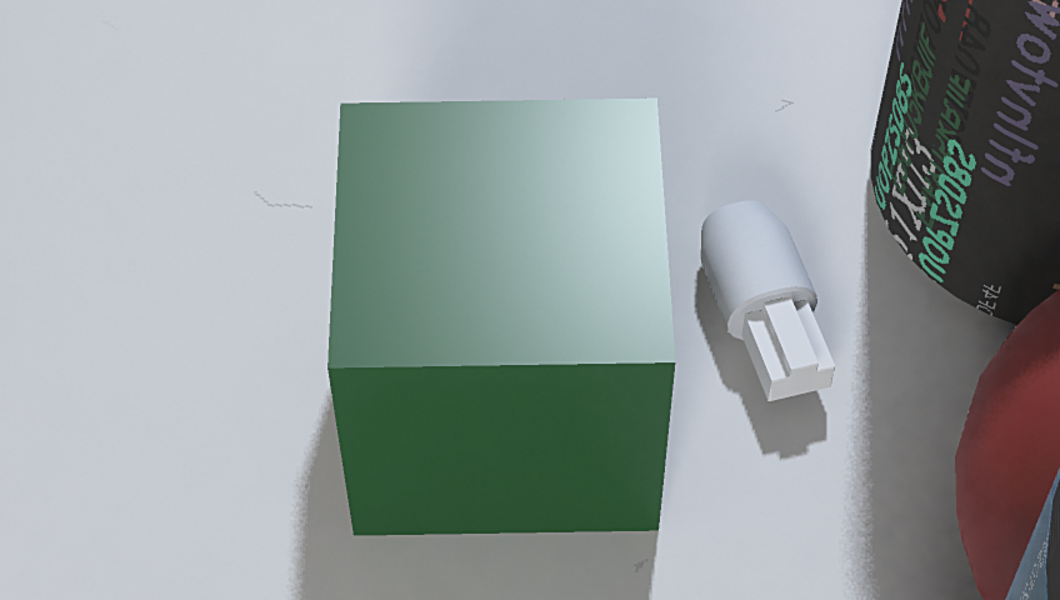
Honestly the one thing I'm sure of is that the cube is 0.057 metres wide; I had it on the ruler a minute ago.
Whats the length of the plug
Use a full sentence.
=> The longest visible dimension of the plug is 0.042 metres.
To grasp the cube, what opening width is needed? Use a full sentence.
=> The physical width of the cube comes out to 0.057 metres.
